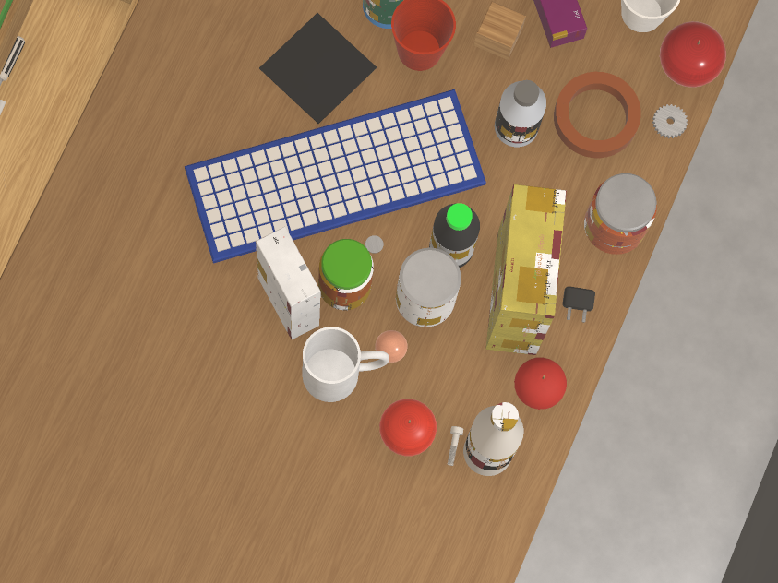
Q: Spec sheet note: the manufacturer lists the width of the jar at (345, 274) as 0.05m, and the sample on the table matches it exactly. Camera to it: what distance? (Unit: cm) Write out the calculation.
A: Real span ≈ 5.0 cm (as stated)
Endpoints: (318, 274), (372, 274)
Apparent span = 372 - 318 = 54 px
Focal length ≈ 2200 px
Distance = focal length * real span / apparent span = 2200 * 5.0 / 54 = 203.7 cm
